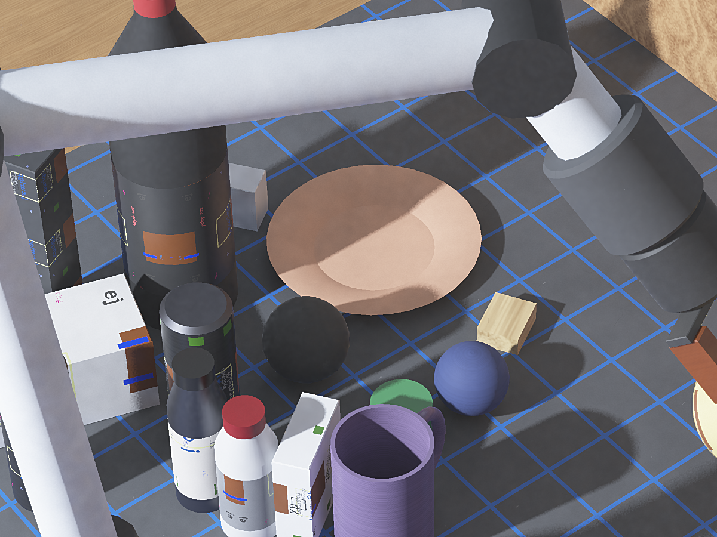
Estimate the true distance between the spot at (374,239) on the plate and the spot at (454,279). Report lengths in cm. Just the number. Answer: 9
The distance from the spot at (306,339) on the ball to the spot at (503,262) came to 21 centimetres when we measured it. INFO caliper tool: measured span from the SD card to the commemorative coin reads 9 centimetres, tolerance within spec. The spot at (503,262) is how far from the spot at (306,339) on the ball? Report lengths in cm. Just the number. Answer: 21
